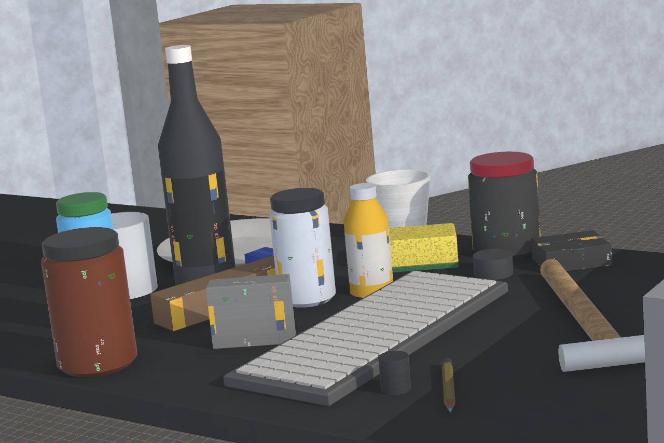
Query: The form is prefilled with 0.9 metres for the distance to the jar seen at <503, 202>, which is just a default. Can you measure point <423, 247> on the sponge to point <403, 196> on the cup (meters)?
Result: 0.1 metres
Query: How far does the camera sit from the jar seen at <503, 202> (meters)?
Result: 1.7 metres
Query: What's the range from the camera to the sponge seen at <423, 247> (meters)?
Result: 1.7 metres
